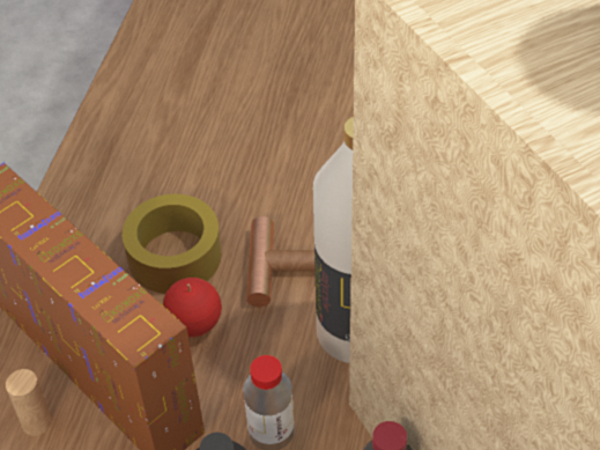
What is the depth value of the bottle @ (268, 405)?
1054 mm
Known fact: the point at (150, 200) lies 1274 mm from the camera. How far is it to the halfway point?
637 mm
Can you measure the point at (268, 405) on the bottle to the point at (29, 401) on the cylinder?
238 mm
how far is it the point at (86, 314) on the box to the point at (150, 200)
296 mm
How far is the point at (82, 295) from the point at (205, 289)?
194 mm
